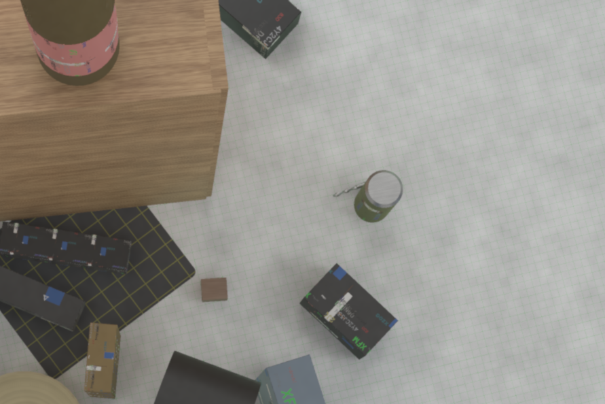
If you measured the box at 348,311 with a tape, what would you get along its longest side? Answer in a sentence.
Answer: Along its longest axis, the box at 348,311 measures 12 cm.
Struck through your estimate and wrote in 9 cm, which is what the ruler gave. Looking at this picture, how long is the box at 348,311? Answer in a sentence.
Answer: Along its longest axis, the box at 348,311 measures 9 cm.
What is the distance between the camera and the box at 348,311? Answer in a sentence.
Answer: In camera coordinates, the box at 348,311 has a depth of 164 cm.
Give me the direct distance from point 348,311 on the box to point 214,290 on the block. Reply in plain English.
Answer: Straight-line distance, point 348,311 on the box to point 214,290 on the block: 15 cm.
